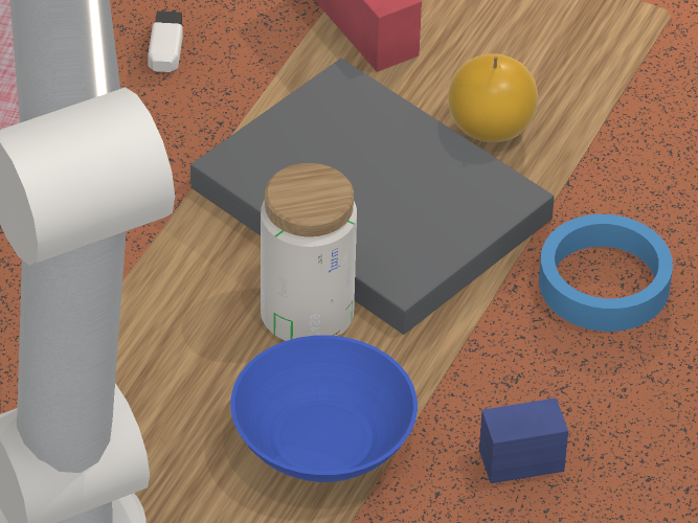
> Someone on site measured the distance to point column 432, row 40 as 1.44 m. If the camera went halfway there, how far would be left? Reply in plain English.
It works out to 0.72 m.
